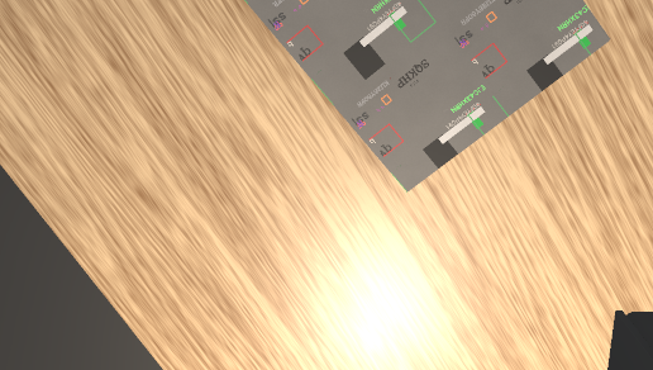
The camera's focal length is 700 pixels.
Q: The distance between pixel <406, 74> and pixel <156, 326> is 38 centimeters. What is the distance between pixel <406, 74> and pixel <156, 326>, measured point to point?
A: 38 centimeters
